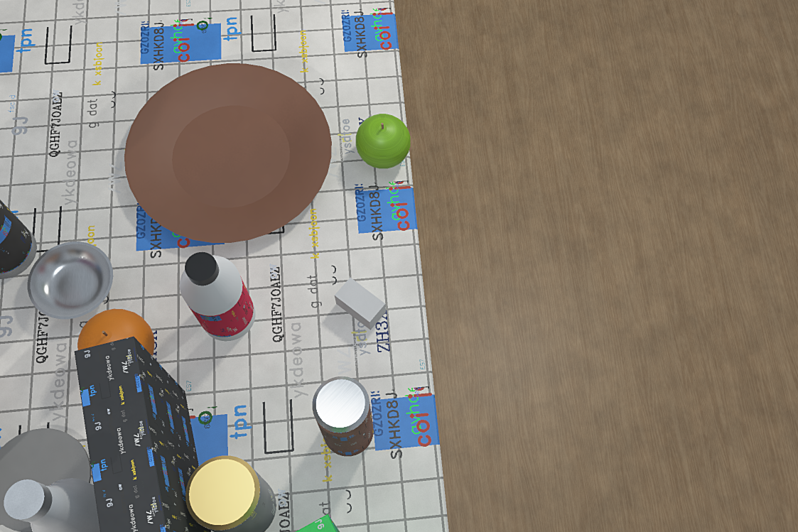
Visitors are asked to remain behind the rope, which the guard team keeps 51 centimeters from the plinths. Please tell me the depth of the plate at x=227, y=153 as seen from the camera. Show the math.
Actual size ≈ 23.8 cm
Edge pixels: (124, 153), (330, 153)
Apparent size = 330 − 124 = 206 px
Focal length ≈ 900 px
Distance from the camera = focal length × actual size ÷ apparent size = 900 × 23.8 ÷ 206 = 104.0 cm
